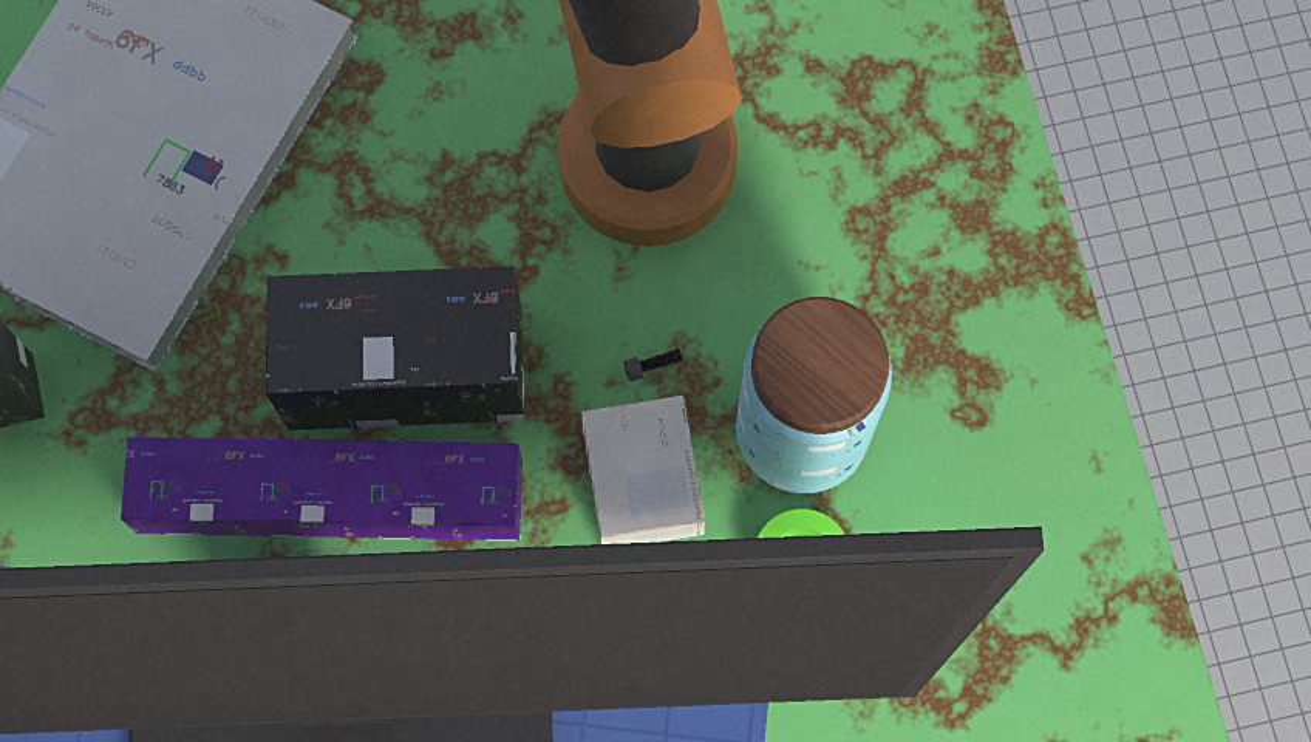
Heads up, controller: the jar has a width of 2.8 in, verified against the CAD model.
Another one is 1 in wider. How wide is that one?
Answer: 3.8 in.
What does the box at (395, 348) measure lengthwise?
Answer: Around 5.3 in.
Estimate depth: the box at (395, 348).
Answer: Around 44.8 in.
